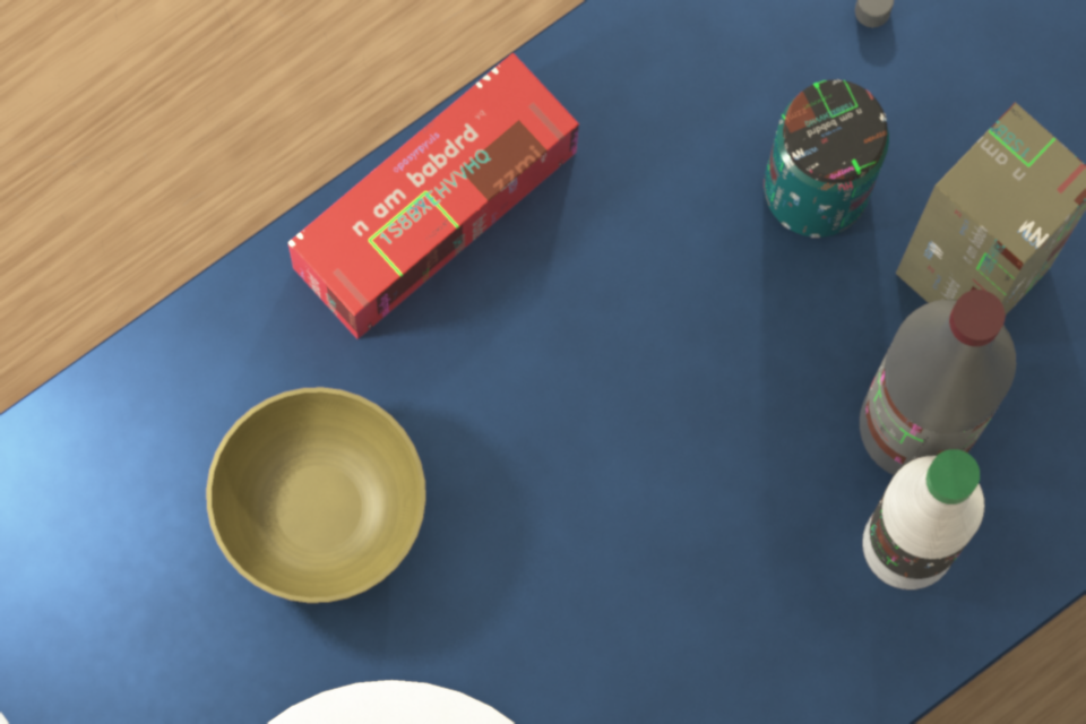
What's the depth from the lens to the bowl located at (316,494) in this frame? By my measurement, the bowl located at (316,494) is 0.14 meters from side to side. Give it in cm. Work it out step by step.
True size = 14.0 cm, as given
Edges: (207, 495), (424, 495)
Size in the image = 424 - 207 = 217 px
Focal length ≈ 3680 px
Distance = focal length × true size / size in the image = 3680 × 14.0 / 217 = 237.4 cm
